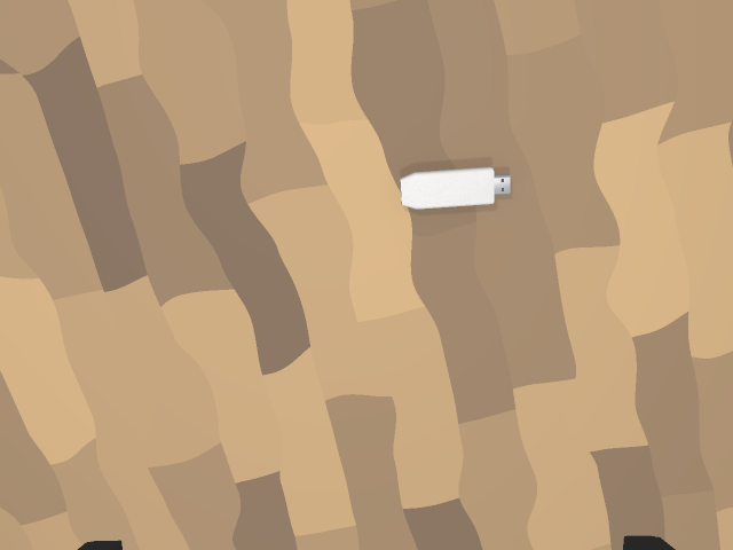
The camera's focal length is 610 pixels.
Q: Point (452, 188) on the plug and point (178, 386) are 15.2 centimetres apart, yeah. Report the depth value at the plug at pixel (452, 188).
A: 24.7 centimetres
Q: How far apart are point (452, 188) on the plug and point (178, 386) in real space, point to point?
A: 15.2 centimetres
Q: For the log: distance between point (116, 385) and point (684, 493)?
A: 27.2 centimetres
